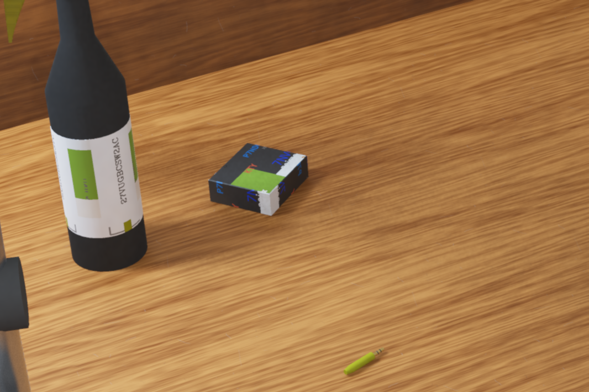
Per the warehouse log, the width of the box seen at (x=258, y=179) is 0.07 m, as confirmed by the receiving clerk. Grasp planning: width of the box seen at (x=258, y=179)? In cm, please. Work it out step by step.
Actual span = 7.0 cm (from the question)
There's nothing to calculate: the width is 7.0 cm.
